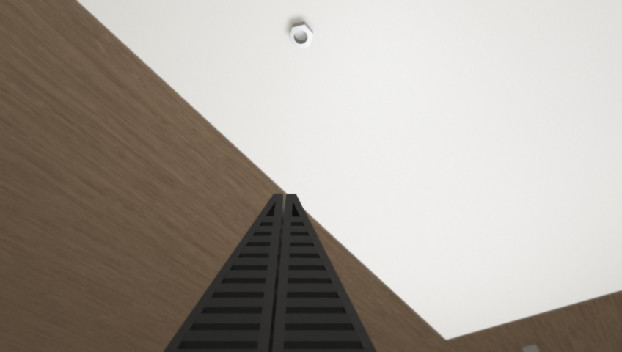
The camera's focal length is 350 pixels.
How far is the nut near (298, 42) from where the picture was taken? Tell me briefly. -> 321 mm.
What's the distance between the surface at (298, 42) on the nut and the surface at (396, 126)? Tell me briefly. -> Approximately 139 mm.
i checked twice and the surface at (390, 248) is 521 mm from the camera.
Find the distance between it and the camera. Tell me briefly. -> You said it's 521 mm.
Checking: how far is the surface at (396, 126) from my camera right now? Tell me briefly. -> The depth is 385 mm.
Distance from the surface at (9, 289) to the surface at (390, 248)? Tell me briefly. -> 2371 mm
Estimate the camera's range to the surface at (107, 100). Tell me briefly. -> Depth: 1202 mm.
